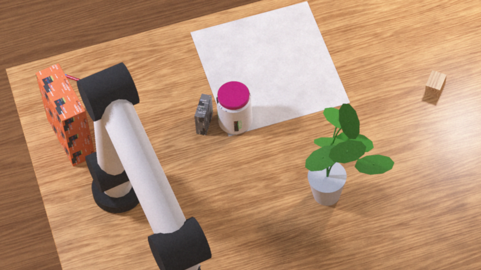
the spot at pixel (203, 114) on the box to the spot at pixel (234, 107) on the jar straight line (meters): 0.09
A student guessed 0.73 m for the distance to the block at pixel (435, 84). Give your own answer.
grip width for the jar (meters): 0.08
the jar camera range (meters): 3.85
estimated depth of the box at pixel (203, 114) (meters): 3.89
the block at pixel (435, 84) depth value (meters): 3.97
